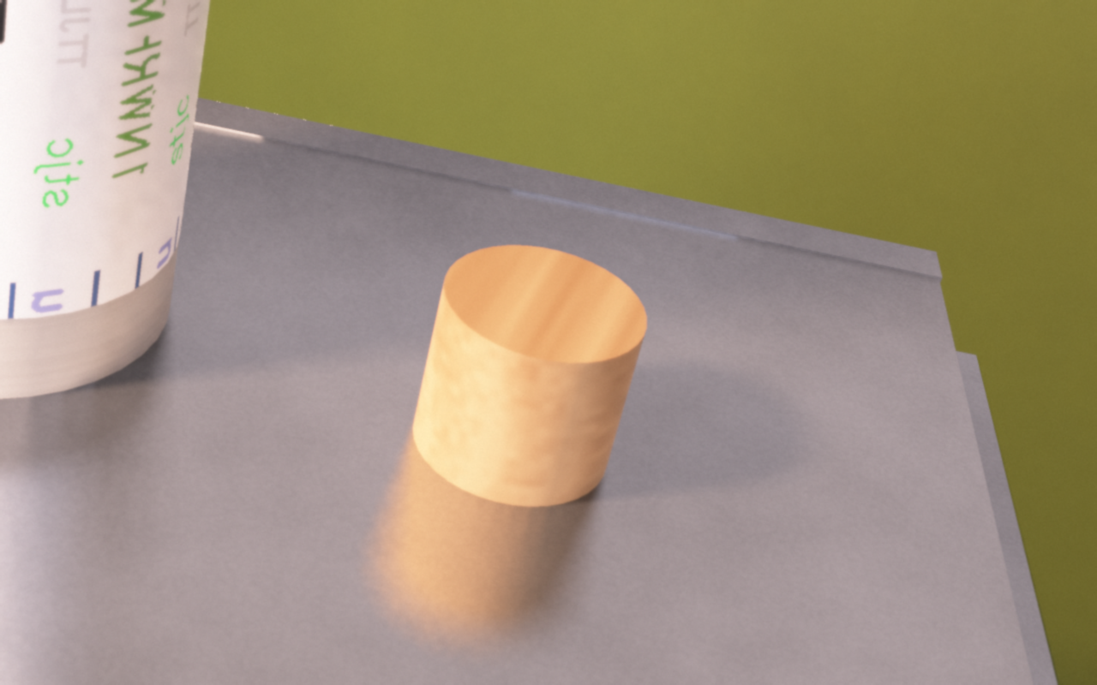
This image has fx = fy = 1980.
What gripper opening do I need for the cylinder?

Around 31 millimetres.

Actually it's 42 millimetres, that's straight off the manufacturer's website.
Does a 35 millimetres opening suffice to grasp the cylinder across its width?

No.

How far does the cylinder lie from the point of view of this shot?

Around 398 millimetres.

